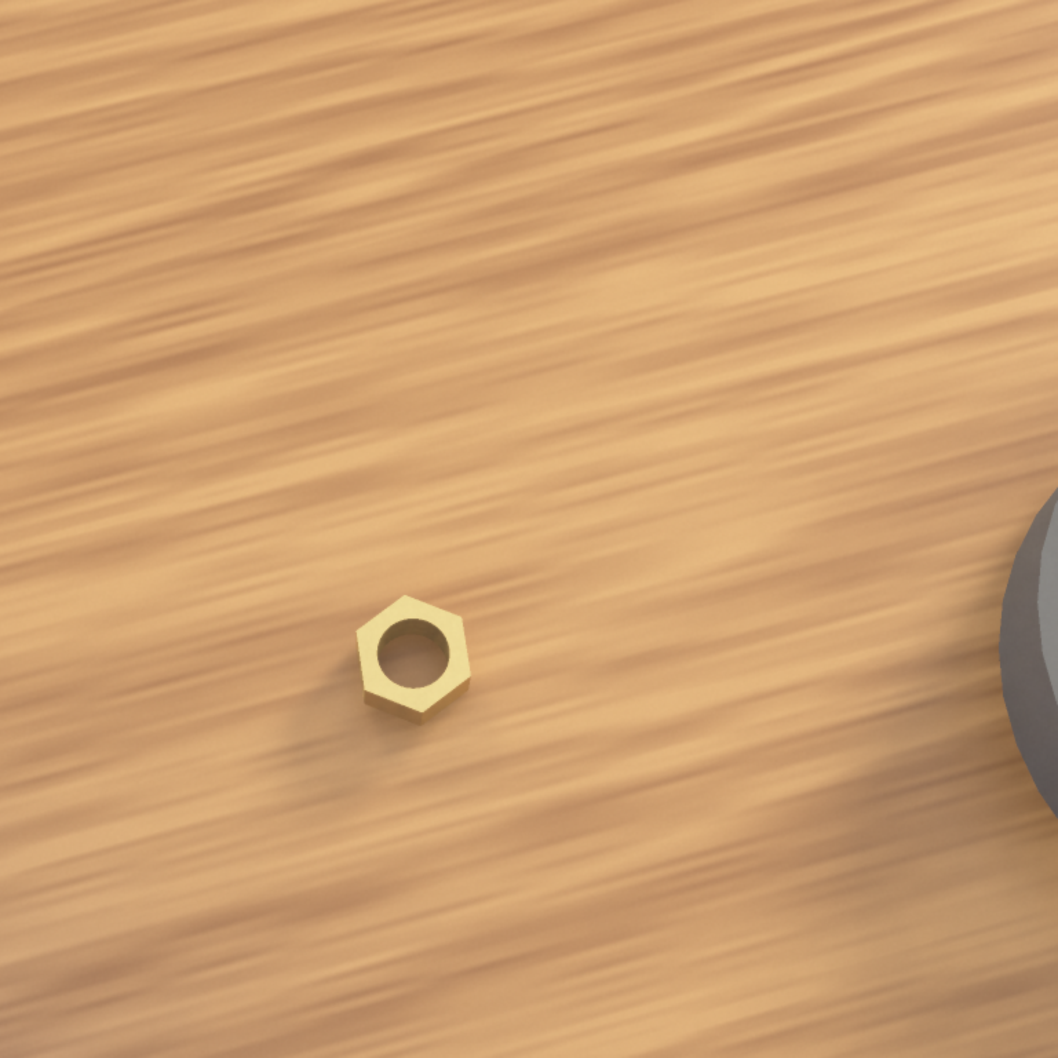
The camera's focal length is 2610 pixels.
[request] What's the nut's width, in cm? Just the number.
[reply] 1.3
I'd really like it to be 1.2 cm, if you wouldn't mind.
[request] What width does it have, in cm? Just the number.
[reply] 1.3
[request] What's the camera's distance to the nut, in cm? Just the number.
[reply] 31.6
